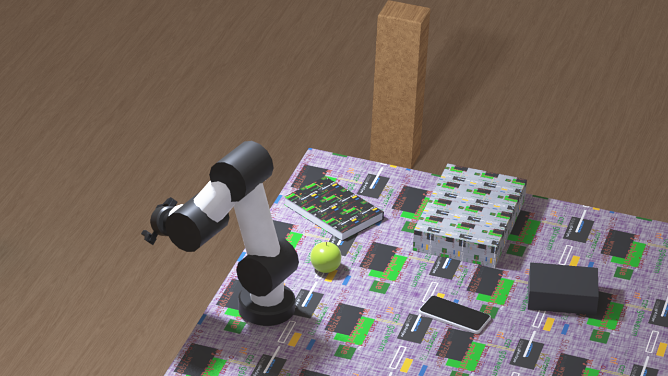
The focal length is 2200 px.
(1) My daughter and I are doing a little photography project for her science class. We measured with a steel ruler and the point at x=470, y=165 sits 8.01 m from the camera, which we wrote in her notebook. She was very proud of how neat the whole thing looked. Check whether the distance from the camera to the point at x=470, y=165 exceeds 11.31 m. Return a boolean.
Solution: false
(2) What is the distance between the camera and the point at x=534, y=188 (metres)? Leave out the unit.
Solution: 7.9
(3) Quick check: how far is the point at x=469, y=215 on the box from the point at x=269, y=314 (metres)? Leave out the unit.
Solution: 0.71
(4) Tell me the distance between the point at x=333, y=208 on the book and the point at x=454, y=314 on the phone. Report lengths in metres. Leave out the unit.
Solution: 0.56
